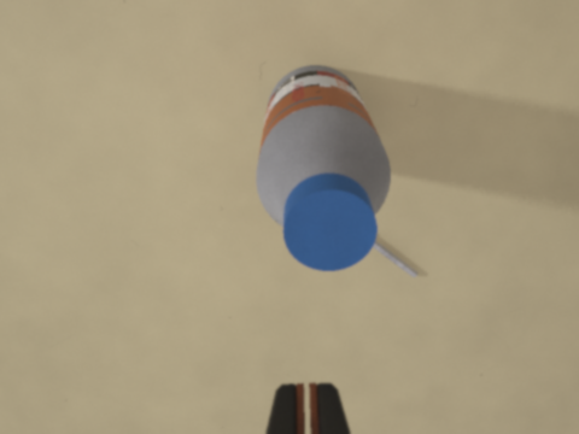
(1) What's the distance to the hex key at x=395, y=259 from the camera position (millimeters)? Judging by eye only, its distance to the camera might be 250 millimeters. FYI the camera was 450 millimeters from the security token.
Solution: 311 mm
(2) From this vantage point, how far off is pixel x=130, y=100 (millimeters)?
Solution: 268 mm
